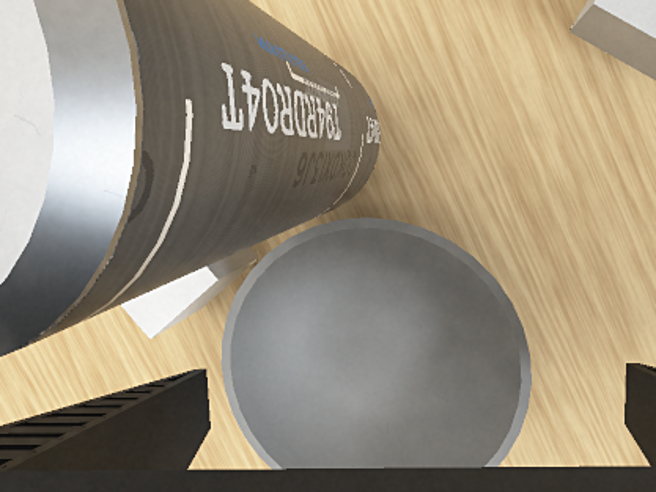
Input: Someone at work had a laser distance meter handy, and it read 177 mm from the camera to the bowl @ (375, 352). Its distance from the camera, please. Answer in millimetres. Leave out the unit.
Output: 177
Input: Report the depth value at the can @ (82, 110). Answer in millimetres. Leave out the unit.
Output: 42
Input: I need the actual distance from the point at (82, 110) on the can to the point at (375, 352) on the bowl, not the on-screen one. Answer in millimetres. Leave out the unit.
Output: 148
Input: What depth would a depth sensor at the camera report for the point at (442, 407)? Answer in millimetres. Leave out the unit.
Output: 171
